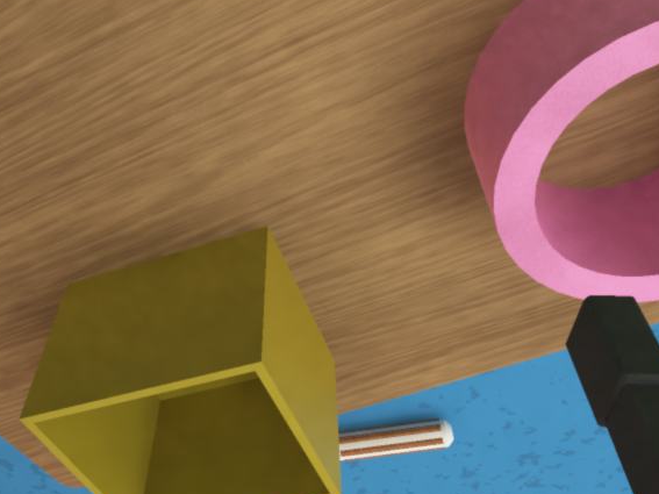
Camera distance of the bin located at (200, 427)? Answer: 31.9 cm
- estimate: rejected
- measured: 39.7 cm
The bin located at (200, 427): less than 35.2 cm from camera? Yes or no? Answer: no
